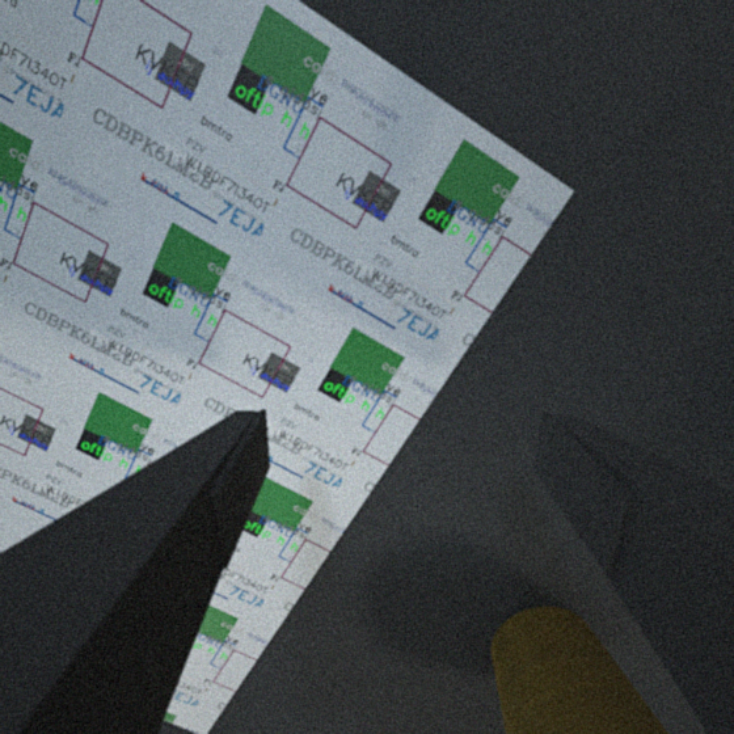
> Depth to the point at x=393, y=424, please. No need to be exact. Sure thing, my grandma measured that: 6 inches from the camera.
That's given as 6 inches.
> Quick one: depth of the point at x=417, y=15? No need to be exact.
The depth is 5 inches.
